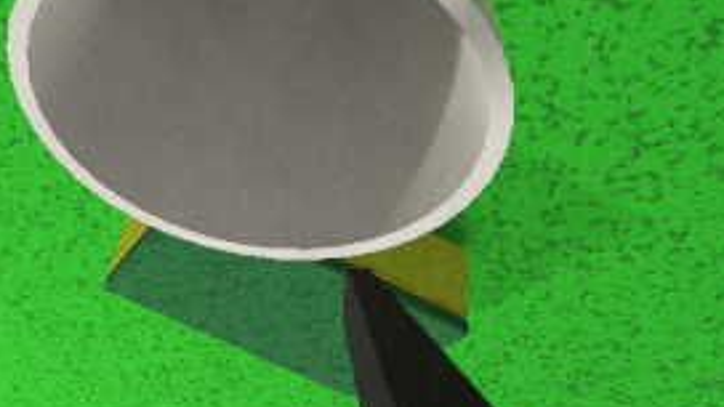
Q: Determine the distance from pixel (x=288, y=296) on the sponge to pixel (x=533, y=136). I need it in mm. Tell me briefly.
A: Roughly 91 mm in a straight line.
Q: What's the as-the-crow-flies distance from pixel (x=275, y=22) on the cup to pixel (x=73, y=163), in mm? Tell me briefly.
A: Somewhere around 60 mm.
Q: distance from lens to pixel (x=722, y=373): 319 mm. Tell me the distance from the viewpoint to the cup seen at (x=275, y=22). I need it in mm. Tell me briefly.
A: 159 mm.
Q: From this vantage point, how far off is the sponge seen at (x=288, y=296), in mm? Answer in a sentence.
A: That's 251 mm.
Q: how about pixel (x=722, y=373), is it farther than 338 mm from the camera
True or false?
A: False.
